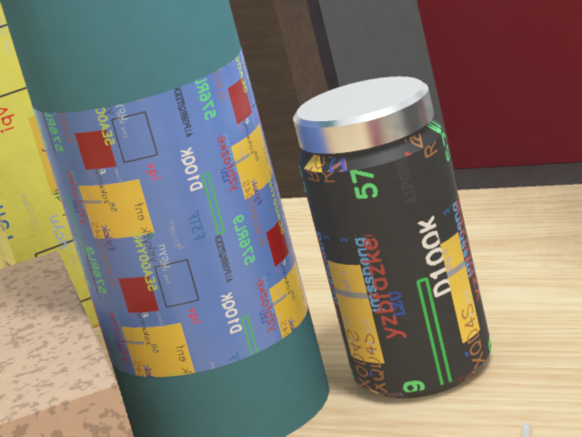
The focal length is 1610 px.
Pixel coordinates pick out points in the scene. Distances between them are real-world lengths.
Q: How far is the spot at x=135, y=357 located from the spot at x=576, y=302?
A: 8 in
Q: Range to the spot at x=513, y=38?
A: 139 in
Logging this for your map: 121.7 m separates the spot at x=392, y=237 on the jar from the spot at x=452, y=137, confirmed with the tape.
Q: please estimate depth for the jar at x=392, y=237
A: 25.2 in
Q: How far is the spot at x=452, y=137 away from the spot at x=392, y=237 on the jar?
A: It looks closer to 121.7 in, so I'd double-check that 121.7 m.
